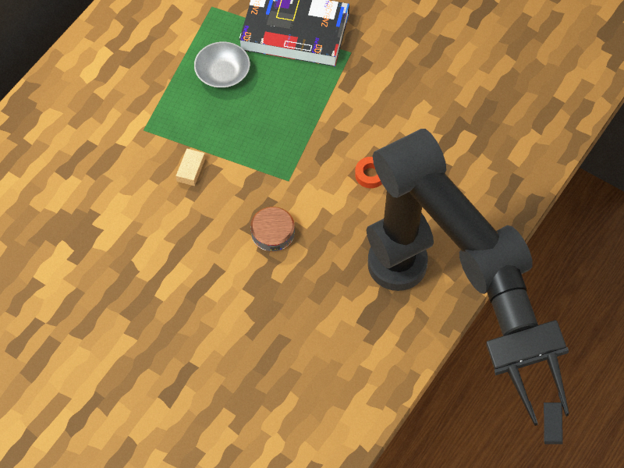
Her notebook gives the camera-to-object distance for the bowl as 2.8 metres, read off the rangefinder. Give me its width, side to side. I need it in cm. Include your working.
Depth: about 280.0 cm (from the question)
Endpoints: (194, 64), (249, 64)
Span in the image = 249 - 194 = 55 px
Focal length: about 1510 px
Physical span = depth * span in the image / focal length = 280.0 * 55 / 1510 = 10.2 cm
